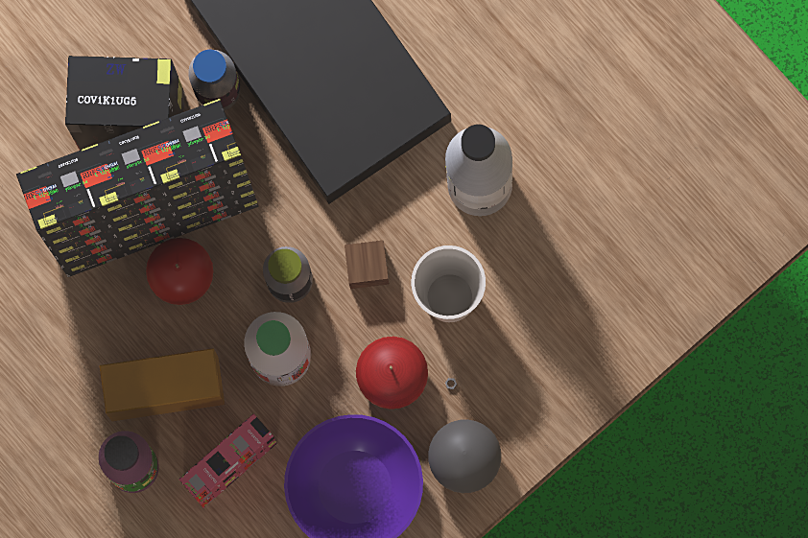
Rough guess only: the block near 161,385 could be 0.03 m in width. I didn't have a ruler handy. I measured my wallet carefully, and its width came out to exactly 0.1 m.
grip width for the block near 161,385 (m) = 0.05
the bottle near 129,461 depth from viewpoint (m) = 4.03
